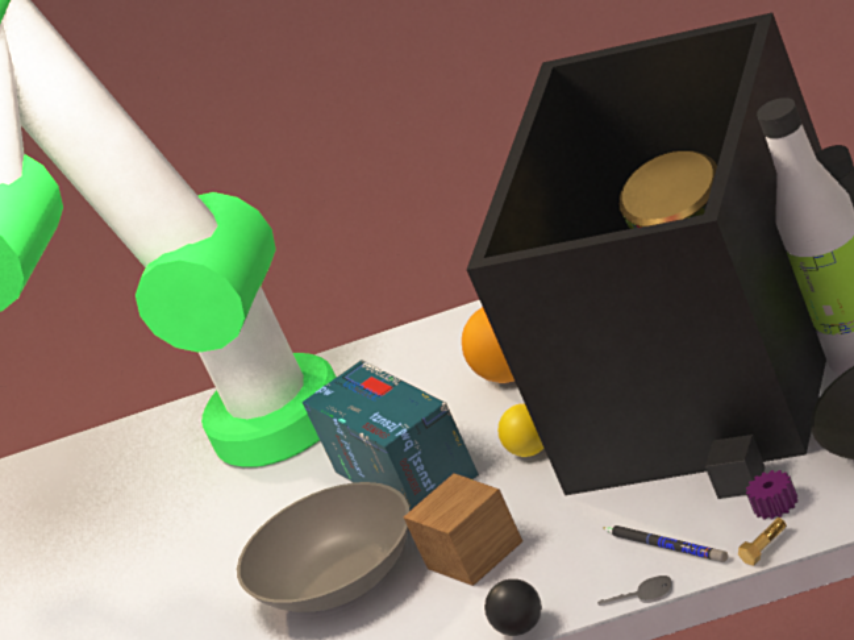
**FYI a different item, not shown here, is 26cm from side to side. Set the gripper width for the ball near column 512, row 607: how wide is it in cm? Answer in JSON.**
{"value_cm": 4}

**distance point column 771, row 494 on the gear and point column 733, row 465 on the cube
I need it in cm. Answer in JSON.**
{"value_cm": 5}

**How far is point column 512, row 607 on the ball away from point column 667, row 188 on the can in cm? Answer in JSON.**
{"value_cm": 40}

